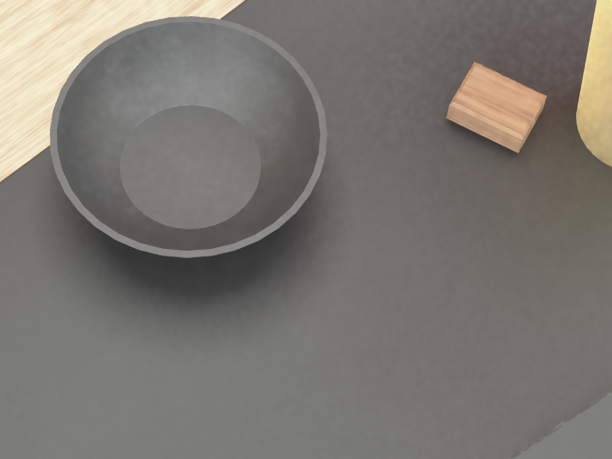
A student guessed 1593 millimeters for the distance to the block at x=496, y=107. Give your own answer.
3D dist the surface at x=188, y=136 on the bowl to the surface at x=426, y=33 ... 124 millimeters
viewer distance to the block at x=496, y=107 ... 725 millimeters
